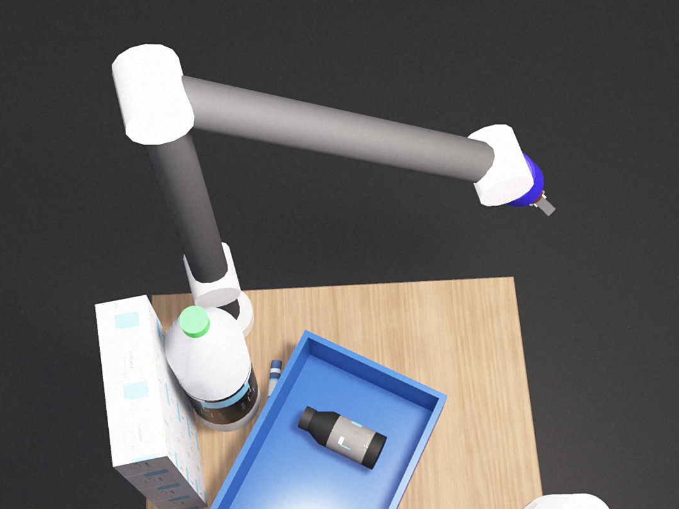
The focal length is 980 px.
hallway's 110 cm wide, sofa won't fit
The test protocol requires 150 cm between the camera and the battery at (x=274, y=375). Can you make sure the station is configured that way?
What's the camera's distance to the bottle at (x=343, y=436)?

I'd estimate 123.2 cm.

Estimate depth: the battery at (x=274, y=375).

Depth: 130 cm.

